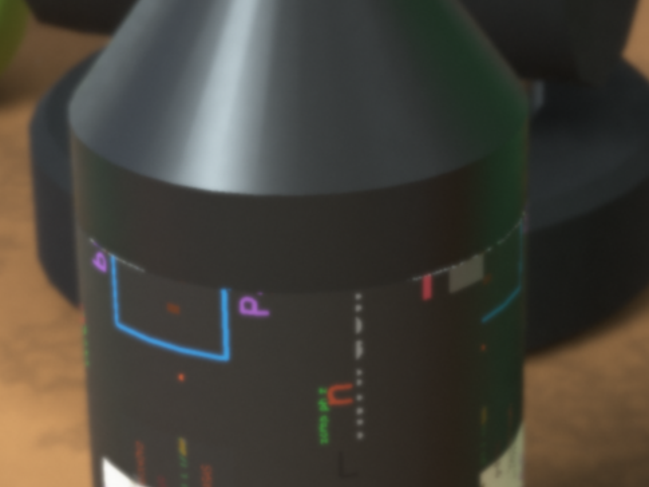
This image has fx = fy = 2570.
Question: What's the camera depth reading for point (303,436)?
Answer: In camera coordinates, point (303,436) has a depth of 369mm.

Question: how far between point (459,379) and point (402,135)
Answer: A string stretched from point (459,379) to point (402,135) would measure 40mm.

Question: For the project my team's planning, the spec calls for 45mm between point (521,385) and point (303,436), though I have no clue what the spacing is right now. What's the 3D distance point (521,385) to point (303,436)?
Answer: The distance from point (521,385) to point (303,436) is 43mm.

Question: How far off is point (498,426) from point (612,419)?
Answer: As the crow flies, point (612,419) to point (498,426) is 127mm.

